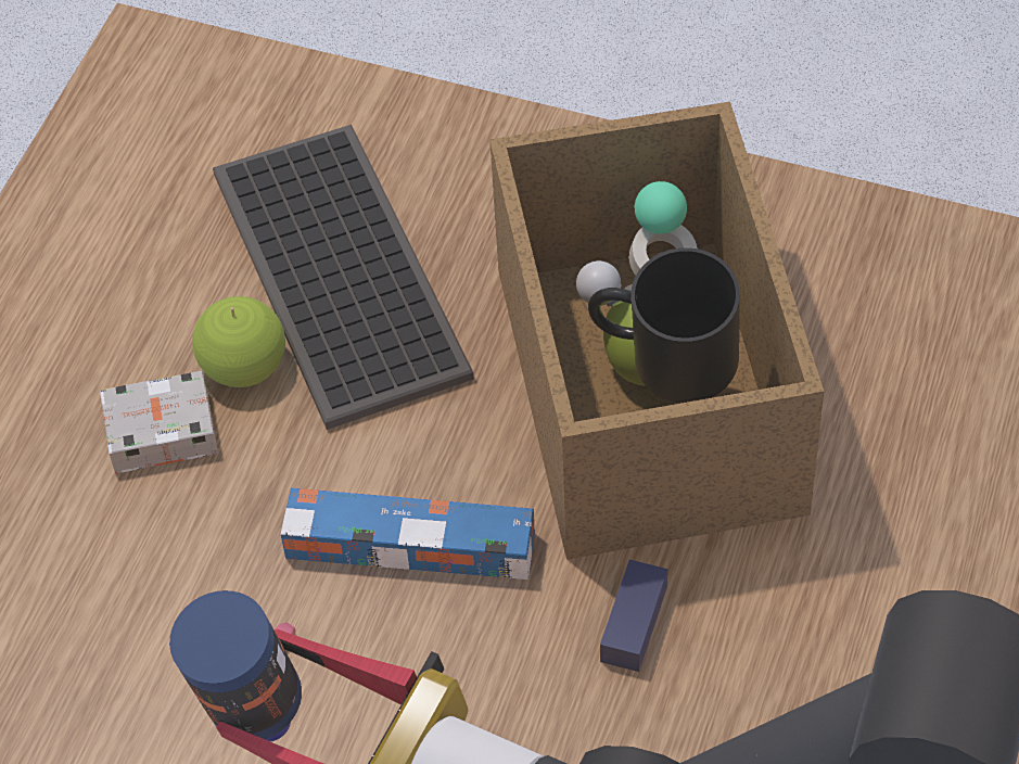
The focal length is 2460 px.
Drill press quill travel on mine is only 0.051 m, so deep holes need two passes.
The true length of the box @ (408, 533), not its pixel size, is 0.2 m.
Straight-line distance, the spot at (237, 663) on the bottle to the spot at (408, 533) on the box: 0.39 m.
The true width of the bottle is 0.06 m.
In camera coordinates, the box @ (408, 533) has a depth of 1.93 m.
